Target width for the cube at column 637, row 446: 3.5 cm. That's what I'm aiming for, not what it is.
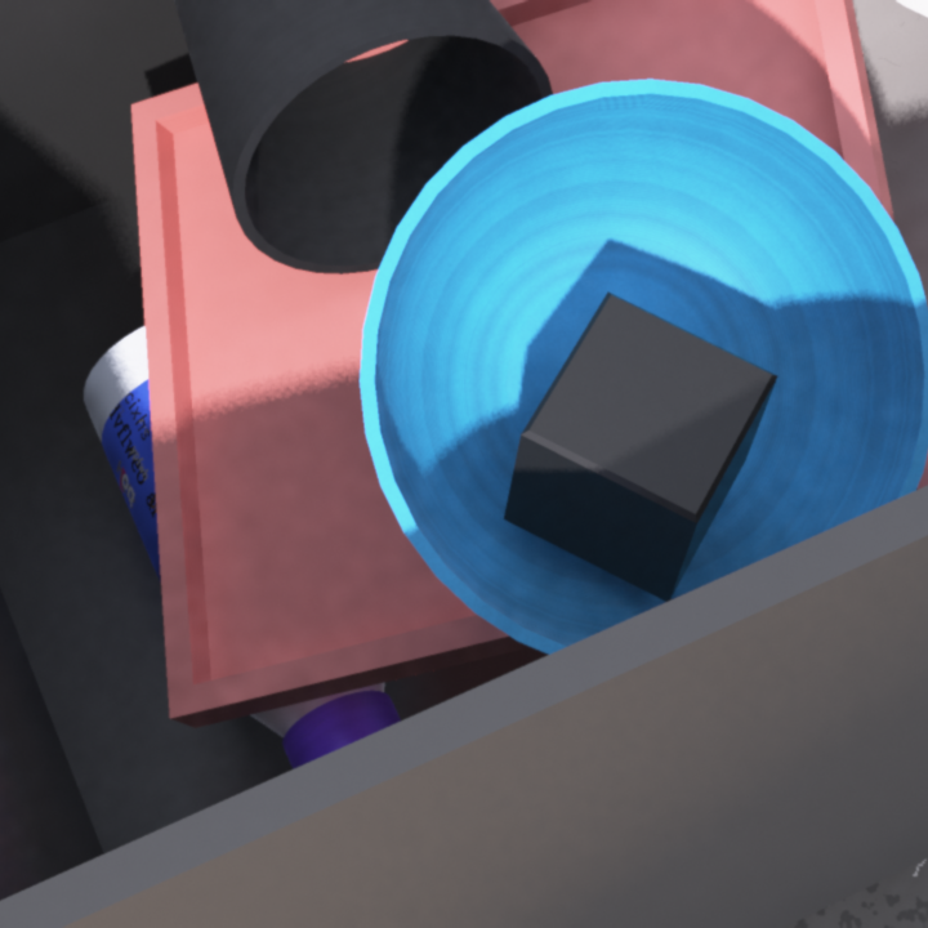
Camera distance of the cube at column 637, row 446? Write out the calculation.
Actual size ~ 4.3 cm
Edge pixels: (544, 398), (728, 491)
Apparent size = sqrt((728 - 544)**2 + (491 - 398)**2) = 206 px
Focal length ~ 2360 px
Distance = focal length * actual size / apparent size = 2360 * 4.3 / 206 = 49.3 cm
